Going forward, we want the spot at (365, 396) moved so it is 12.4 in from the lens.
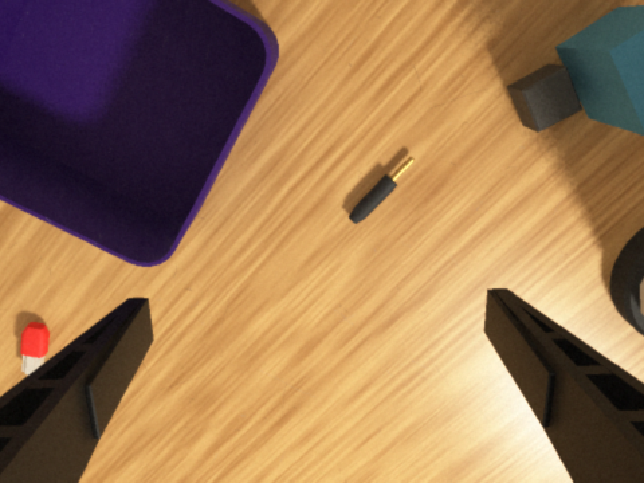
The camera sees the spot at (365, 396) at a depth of 15.8 in.
